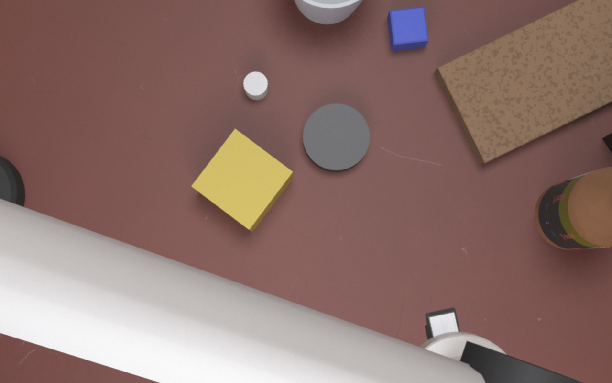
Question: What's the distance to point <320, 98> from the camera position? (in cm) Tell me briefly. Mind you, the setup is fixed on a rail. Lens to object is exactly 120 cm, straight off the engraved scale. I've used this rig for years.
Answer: The camera is 120 cm from point <320, 98>.

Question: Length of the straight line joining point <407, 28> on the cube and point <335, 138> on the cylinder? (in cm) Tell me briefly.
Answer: I get 14.6 cm.

